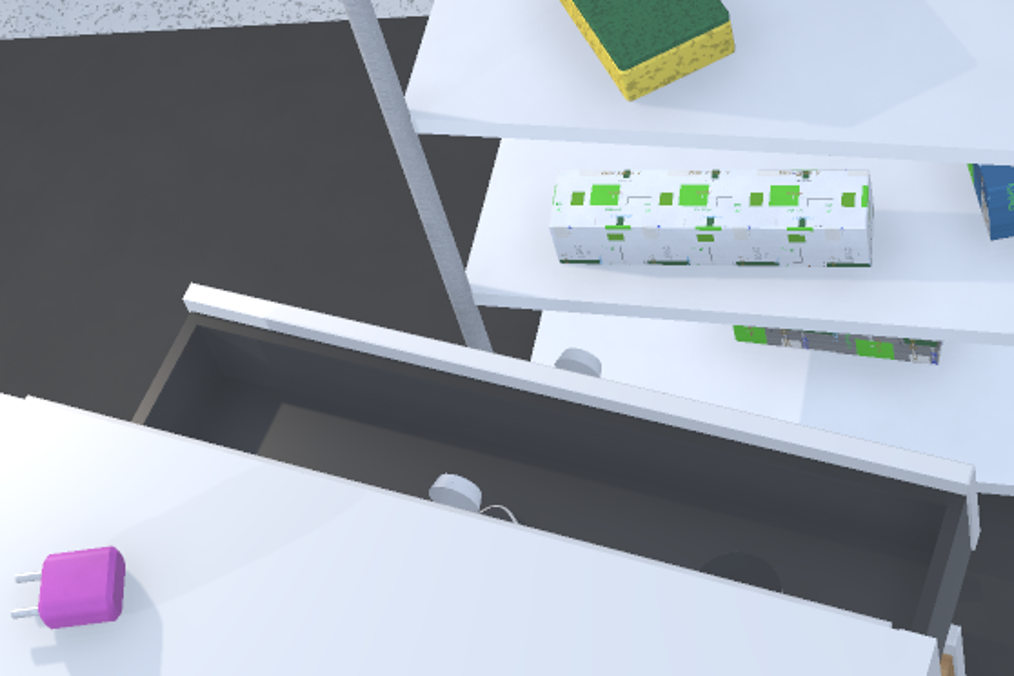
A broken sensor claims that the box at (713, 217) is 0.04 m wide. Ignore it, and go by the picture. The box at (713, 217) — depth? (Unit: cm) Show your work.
Real size ≈ 5.3 cm
Edge pixels: (711, 171), (711, 263)
Apparent size = 263 - 171 = 92 px
Focal length ≈ 2300 px
Depth = focal length * real size / apparent size = 2300 * 5.3 / 92 = 132.5 cm
